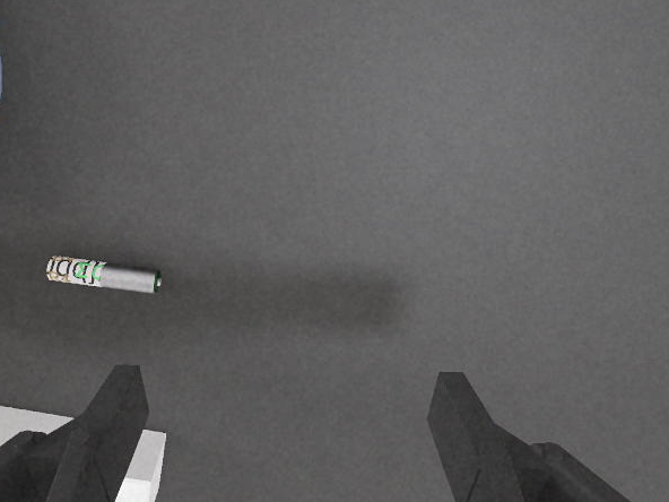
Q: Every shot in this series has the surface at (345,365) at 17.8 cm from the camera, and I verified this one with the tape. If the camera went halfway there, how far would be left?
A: 8.9 cm
